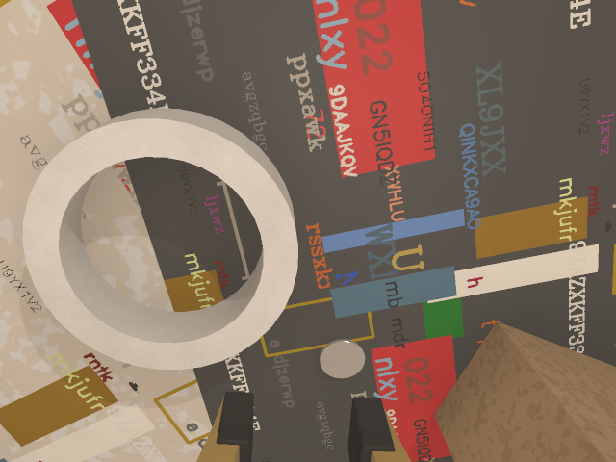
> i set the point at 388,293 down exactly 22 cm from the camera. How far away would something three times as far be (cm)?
It works out to 66 cm.
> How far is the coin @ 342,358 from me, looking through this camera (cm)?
23 cm from the camera.
